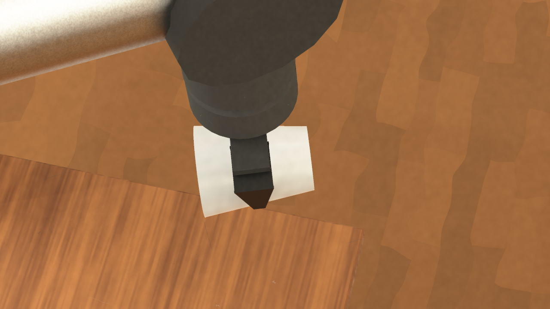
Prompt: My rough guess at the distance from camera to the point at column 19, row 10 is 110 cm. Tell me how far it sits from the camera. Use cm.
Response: 81.3

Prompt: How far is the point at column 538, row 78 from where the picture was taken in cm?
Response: 224.1

